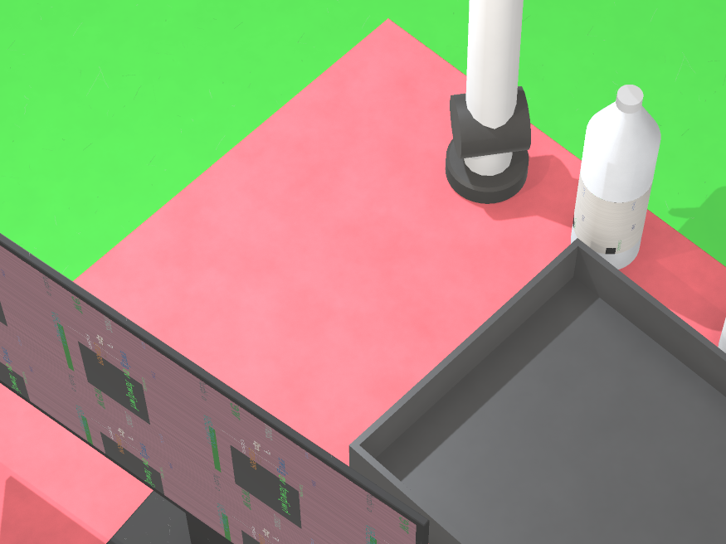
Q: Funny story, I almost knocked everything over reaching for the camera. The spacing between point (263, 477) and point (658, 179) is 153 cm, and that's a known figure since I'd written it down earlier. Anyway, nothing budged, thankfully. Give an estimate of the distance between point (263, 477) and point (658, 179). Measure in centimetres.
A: 153
